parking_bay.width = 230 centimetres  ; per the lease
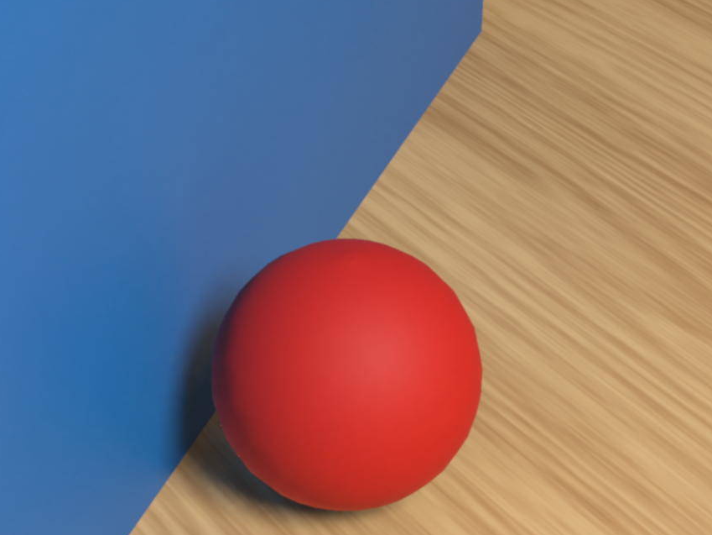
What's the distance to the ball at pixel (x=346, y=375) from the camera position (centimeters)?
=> Roughly 34 centimetres from the viewpoint.
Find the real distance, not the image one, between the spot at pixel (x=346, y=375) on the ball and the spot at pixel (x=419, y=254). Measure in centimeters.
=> About 11.4 centimetres apart.
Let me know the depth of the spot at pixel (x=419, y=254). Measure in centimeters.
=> Around 45.1 centimetres.
